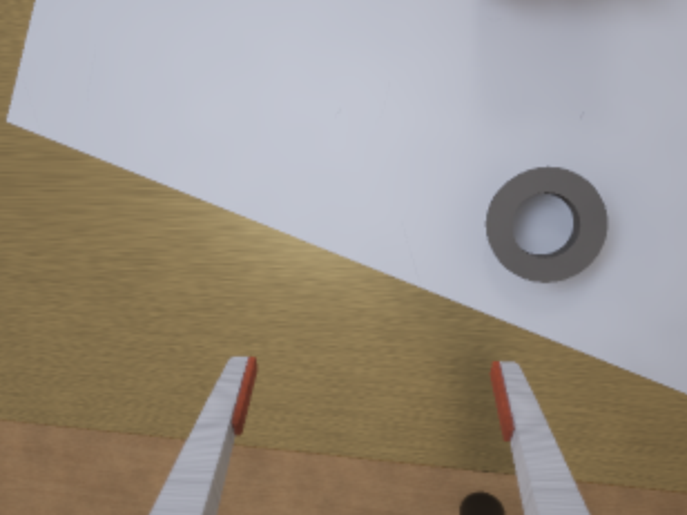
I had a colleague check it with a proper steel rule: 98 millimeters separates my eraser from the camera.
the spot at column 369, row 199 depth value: 289 millimeters
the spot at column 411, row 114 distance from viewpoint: 279 millimeters
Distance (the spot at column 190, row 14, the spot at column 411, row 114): 141 millimeters
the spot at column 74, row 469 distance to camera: 1264 millimeters
